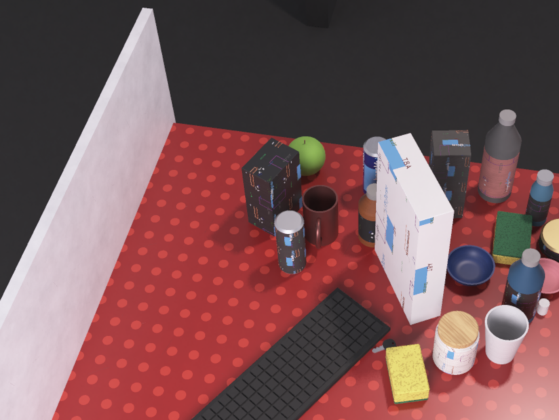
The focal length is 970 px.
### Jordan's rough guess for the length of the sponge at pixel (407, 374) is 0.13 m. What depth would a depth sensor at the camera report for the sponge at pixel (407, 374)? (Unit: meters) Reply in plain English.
The sponge at pixel (407, 374) is at a depth of 1.65 m.

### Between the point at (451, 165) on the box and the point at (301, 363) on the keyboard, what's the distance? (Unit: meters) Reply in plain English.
From the point at (451, 165) on the box to the point at (301, 363) on the keyboard it is 0.46 m.

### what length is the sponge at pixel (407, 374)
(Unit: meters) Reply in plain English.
The overall length of the sponge at pixel (407, 374) works out to 0.1 m.

